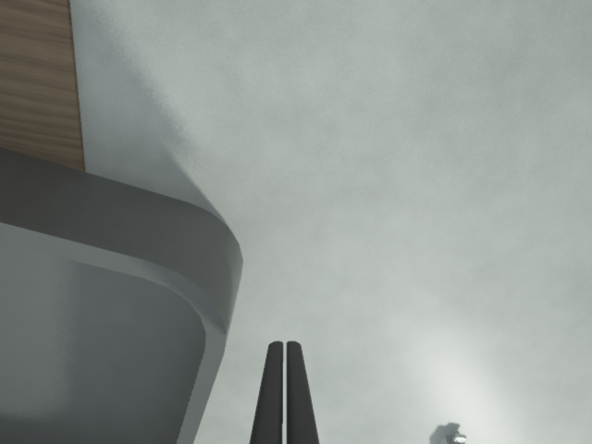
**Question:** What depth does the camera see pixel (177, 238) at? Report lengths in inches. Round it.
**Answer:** 4 inches

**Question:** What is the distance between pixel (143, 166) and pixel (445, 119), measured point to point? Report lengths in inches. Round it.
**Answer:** 5 inches

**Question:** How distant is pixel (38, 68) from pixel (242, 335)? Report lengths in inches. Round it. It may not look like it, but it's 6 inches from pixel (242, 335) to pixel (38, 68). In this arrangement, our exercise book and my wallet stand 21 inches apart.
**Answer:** 6 inches

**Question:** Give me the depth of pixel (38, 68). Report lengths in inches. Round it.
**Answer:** 5 inches

